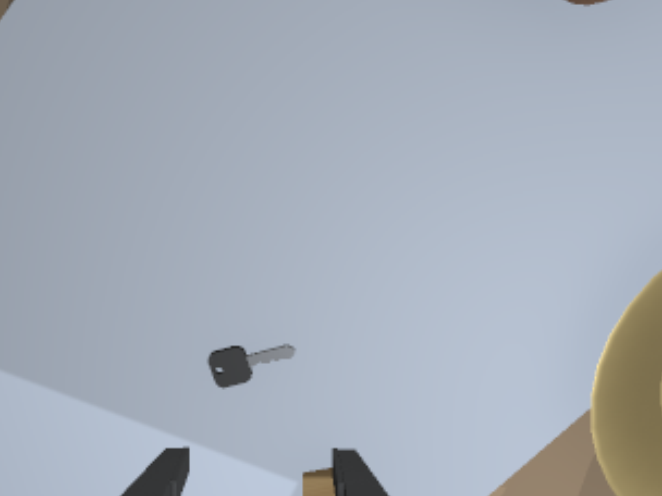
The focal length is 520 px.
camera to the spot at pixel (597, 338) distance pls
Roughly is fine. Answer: Somewhere near 10 in.
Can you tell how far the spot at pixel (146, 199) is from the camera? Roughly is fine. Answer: Depth: 9 in.
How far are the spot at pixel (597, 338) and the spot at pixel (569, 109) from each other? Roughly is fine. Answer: 4 in
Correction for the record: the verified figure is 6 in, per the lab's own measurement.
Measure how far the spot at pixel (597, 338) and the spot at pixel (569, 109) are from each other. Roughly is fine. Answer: Using the given value, 6 in.
